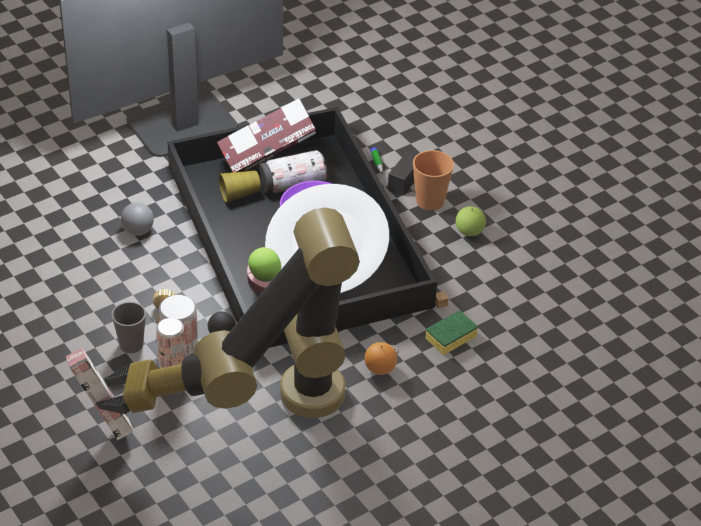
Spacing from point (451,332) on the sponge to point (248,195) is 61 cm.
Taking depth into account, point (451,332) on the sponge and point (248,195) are 61 cm apart.
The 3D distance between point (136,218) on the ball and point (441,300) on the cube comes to 67 cm.
